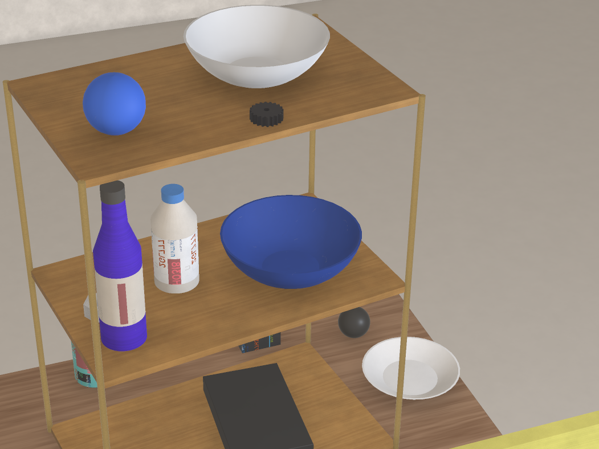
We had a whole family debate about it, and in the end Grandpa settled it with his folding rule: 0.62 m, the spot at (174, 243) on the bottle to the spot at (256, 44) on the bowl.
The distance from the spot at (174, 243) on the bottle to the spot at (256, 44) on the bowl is 0.62 m.
